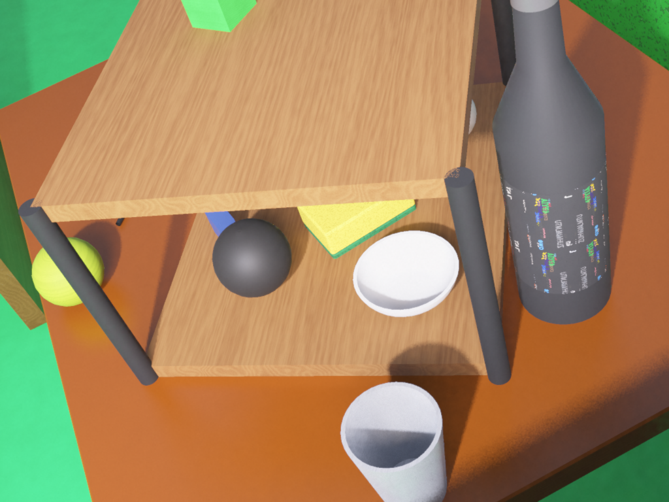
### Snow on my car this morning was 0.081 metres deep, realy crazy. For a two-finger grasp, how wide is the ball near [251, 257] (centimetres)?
6.9 centimeters

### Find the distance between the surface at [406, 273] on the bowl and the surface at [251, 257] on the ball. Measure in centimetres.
13.6 centimeters

